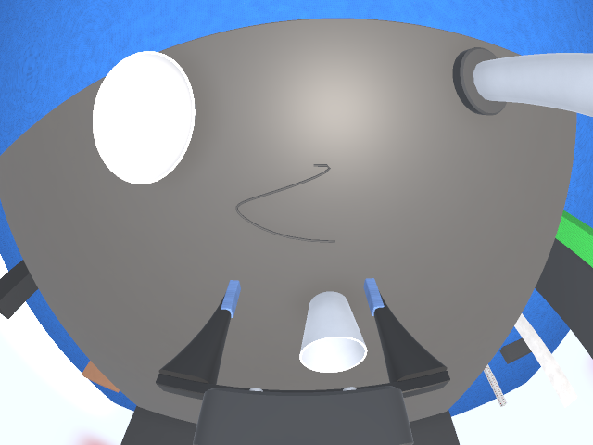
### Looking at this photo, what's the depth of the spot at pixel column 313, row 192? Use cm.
28.6 centimeters

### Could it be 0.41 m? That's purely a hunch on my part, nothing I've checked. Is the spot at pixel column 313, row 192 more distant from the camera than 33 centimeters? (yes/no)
no

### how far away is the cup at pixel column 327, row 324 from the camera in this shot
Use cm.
27.8 centimeters

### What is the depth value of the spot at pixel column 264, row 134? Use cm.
25.9 centimeters

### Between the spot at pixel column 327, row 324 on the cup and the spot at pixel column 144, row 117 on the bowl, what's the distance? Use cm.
35.1 centimeters

